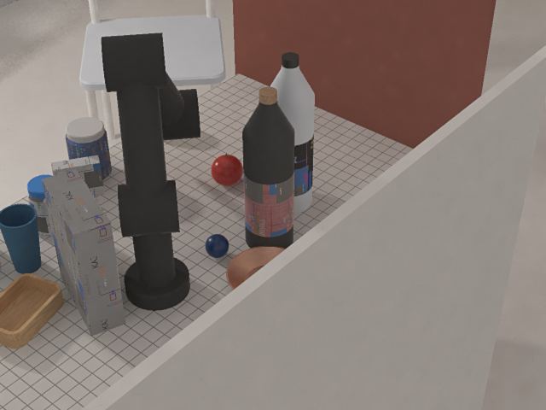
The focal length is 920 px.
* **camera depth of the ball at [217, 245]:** 1.61 m.
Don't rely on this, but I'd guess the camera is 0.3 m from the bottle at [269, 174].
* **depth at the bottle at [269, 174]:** 1.54 m.
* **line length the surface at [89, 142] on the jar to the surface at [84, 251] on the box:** 0.42 m.
